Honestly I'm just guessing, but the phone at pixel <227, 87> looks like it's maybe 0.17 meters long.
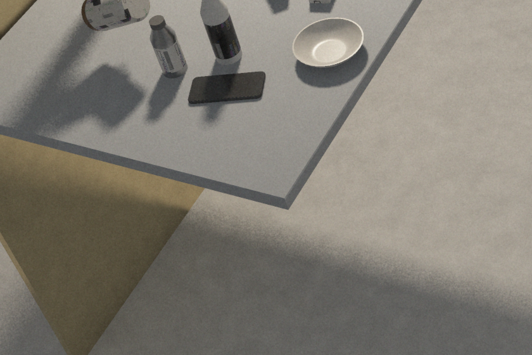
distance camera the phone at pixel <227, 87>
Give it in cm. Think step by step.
Real span: about 14.6 cm
Edges: (190, 90), (263, 84)
Span in the image = sqrt((263 - 190)^2 + (90 - 84)^2) = 73 px
Focal length: about 1240 px
Depth = focal length * real span / span in the image = 1240 * 14.6 / 73 = 248.0 cm
